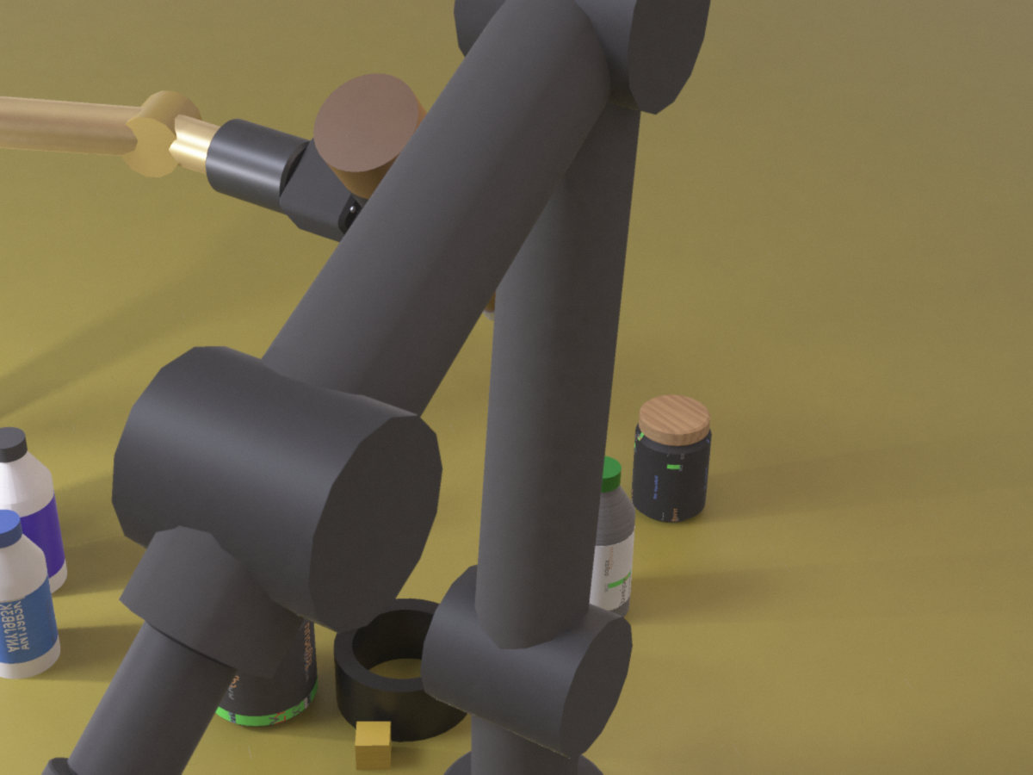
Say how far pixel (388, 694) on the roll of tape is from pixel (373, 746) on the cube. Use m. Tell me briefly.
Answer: roughly 0.037 meters
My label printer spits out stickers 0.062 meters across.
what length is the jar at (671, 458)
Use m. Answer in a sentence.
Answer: It measures roughly 0.108 meters.
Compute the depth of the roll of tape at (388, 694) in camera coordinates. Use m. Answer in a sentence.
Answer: It's about 1.173 meters away.
